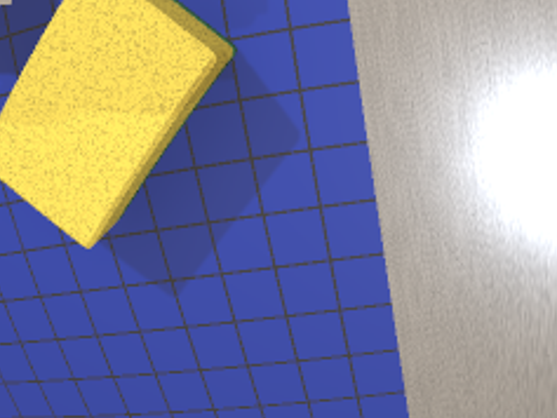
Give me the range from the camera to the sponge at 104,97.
0.221 m
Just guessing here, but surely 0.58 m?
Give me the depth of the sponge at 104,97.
0.221 m
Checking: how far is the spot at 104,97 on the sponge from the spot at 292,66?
0.074 m
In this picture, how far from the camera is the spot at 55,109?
0.226 m
